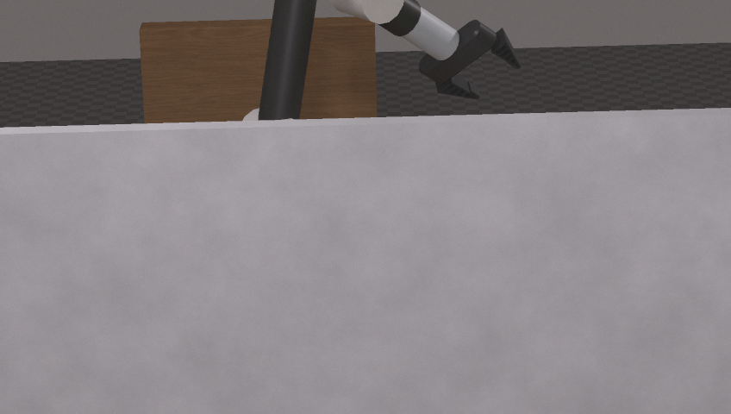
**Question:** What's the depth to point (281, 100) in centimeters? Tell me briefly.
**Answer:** Roughly 262cm.

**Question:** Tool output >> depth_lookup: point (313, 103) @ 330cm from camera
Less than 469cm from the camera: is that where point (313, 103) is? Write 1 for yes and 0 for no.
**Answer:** 1

